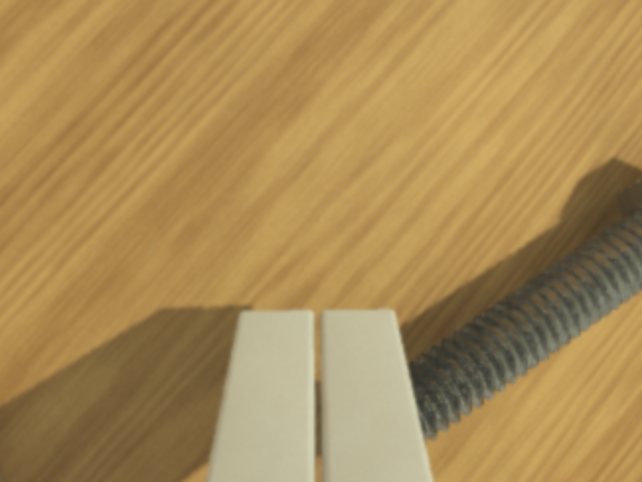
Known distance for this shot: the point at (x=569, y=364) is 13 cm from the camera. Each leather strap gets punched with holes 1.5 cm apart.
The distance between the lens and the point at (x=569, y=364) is 13 cm.
